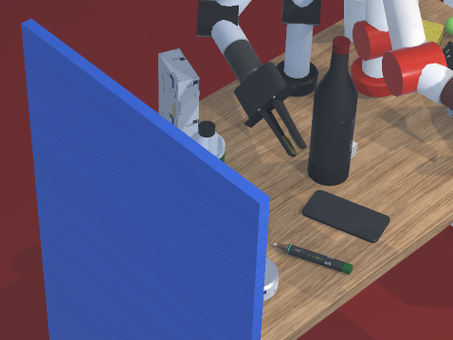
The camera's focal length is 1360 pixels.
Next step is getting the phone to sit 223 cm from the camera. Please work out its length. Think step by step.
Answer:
Distance from the camera: about 239.6 cm
Edge pixels: (308, 200), (383, 230)
Apparent size = sqrt((383 - 308)^2 + (230 - 200)^2) = 81 px
True size = distance from the camera * apparent size / focal length = 239.6 * 81 / 1360 = 14.3 cm
